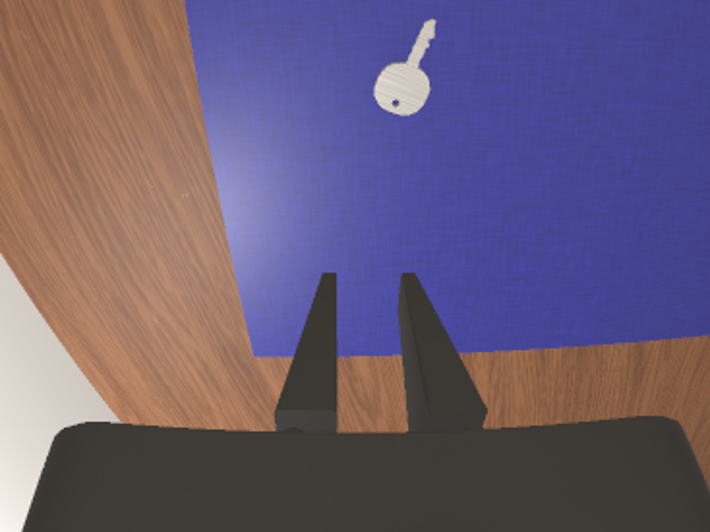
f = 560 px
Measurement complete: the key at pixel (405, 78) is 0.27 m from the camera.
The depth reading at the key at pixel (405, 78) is 0.27 m.
